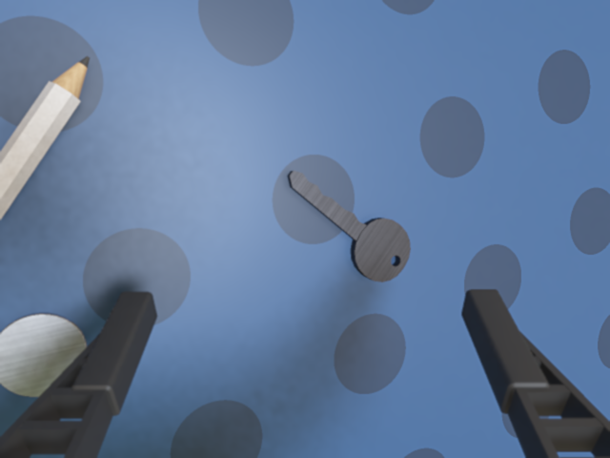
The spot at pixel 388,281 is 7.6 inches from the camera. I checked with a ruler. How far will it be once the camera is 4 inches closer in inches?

3.6

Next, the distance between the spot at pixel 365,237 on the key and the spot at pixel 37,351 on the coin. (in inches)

4.6

